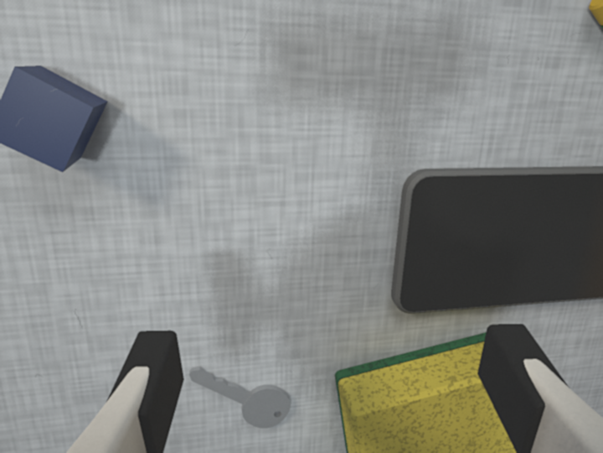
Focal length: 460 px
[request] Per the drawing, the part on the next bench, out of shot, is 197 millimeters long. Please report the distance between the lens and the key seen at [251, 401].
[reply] 229 millimeters
